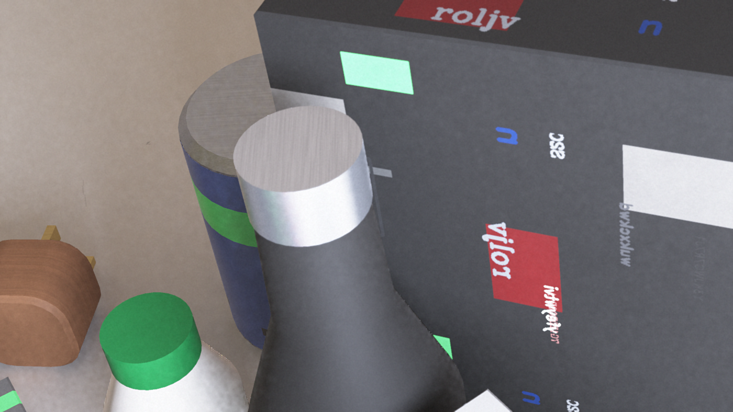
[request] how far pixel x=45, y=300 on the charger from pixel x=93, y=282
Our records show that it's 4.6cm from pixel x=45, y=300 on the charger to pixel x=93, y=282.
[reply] It comes to 4.6cm.
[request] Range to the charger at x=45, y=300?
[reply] 73.1cm from the camera.
